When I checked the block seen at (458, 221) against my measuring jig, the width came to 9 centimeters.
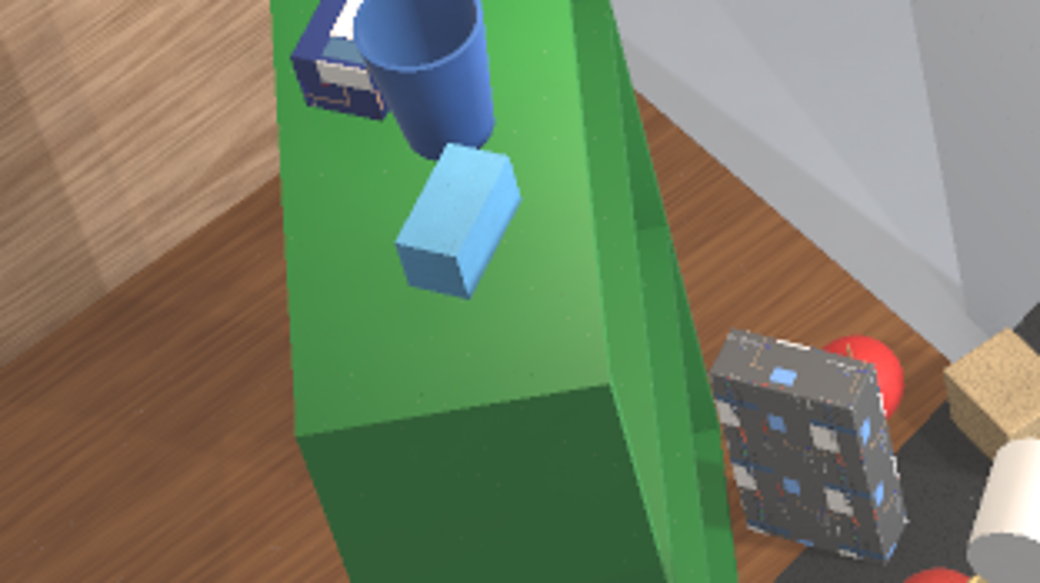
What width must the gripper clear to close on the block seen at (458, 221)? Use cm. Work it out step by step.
True size ≈ 9.0 cm (your figure)
So the width is 9.0 cm.
